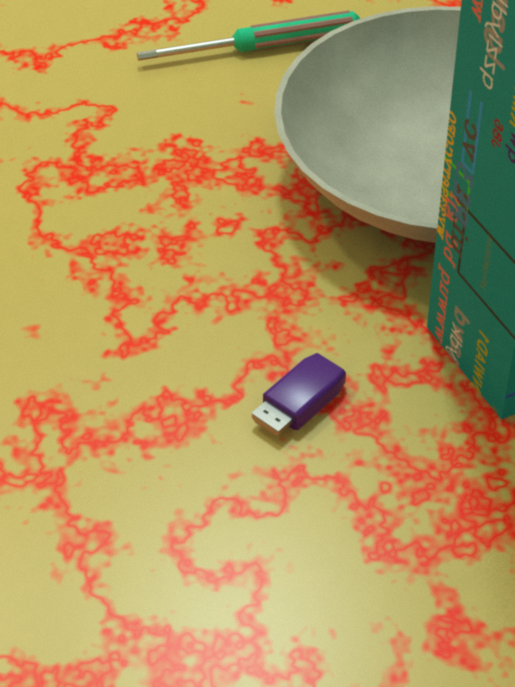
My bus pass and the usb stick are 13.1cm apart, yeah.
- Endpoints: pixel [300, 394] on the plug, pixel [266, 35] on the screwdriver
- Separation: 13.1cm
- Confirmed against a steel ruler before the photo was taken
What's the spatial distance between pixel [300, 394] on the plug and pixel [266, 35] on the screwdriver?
13.1cm
